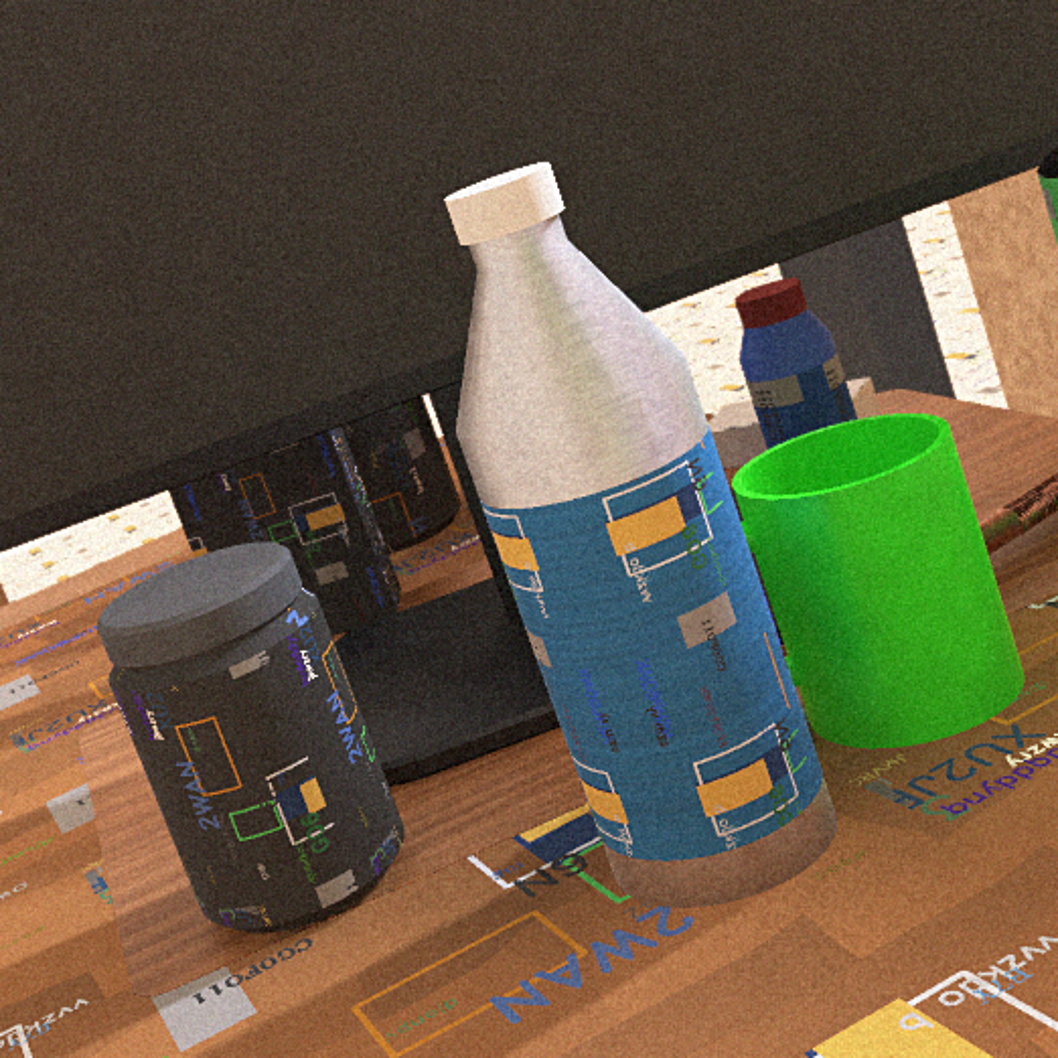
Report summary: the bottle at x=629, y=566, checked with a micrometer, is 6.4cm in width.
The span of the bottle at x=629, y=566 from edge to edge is 6.4cm.
